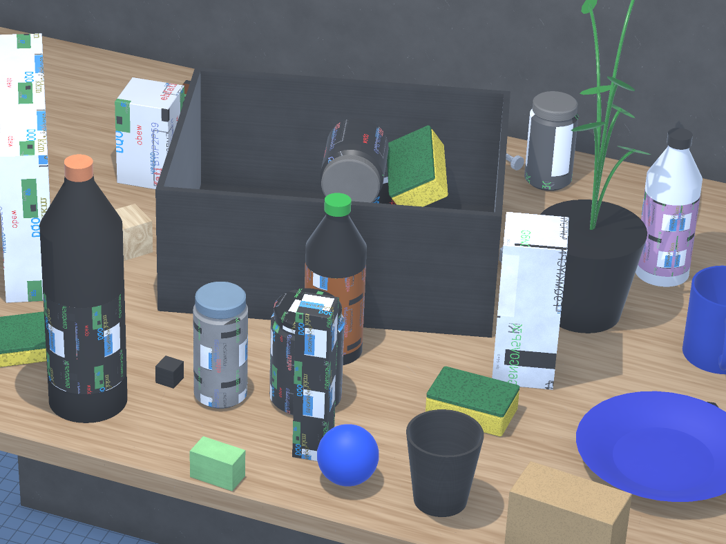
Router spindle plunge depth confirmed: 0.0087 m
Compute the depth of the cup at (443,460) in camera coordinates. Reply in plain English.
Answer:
2.28 m from the camera.
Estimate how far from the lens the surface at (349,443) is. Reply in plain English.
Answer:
That's 2.33 m.
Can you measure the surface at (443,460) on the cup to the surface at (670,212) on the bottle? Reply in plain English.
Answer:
Approximately 0.55 m.
